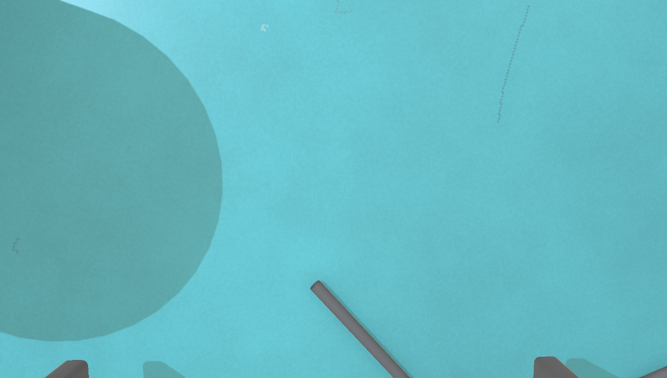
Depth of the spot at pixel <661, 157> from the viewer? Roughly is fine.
14cm
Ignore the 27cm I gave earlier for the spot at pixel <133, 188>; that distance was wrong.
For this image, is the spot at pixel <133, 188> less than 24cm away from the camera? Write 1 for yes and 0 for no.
1
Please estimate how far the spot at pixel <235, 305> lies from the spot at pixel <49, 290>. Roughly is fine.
5cm
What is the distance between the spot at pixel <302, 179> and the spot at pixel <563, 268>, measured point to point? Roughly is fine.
8cm
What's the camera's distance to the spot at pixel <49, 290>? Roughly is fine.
14cm
